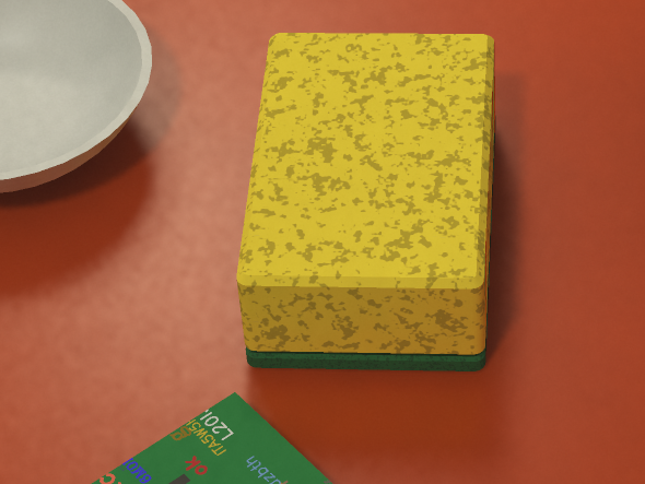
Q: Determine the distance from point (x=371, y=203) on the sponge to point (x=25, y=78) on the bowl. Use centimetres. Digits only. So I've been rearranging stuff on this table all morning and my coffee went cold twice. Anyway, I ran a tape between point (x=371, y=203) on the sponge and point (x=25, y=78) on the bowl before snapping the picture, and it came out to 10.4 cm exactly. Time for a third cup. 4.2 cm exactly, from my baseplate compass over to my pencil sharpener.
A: 10.4
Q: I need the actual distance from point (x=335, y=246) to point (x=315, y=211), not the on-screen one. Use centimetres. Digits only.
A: 1
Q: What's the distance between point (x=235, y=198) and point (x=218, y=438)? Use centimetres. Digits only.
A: 7.3
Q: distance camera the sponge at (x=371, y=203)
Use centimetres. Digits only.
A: 48.4
